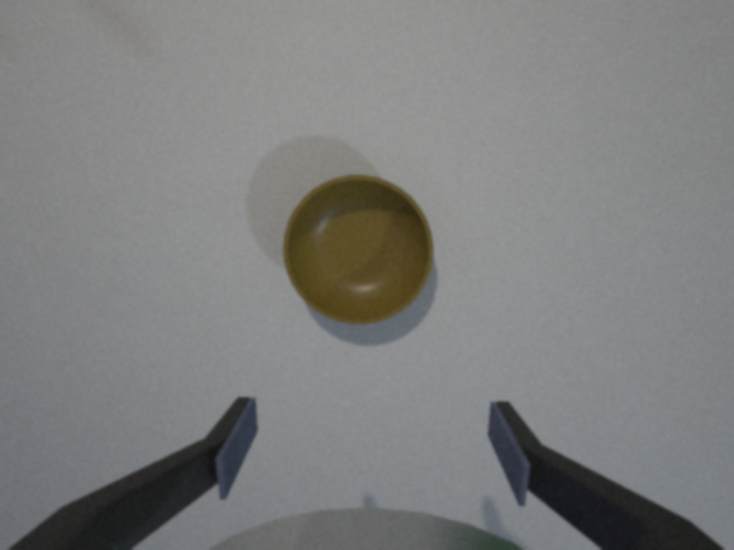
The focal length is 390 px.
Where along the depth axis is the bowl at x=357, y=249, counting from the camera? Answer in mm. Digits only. 273
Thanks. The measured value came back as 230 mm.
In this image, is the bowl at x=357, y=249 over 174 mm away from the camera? Yep
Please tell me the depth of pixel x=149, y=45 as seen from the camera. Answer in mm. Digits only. 217
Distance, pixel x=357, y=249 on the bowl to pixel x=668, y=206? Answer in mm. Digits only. 179
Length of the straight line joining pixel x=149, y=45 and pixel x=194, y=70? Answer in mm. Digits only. 27
